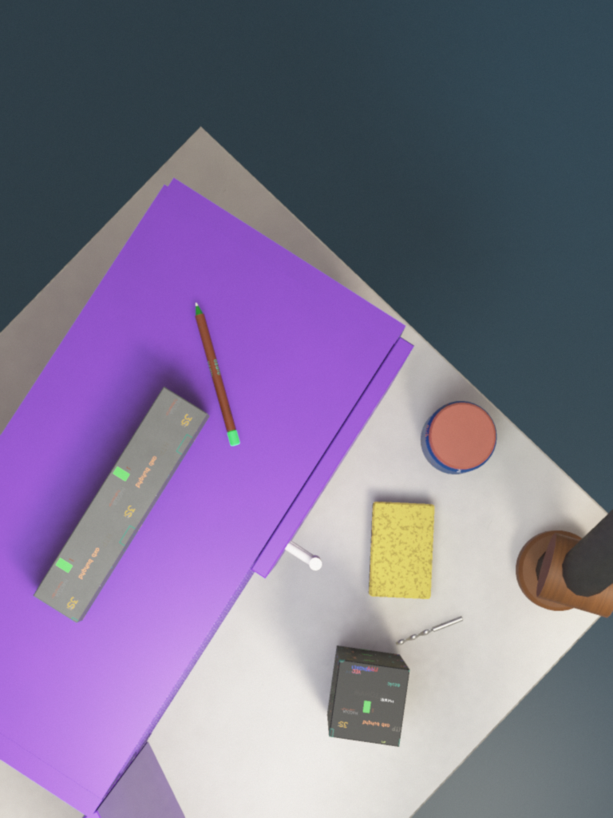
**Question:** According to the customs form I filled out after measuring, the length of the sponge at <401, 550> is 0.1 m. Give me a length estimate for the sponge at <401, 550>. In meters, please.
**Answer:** 0.1 m

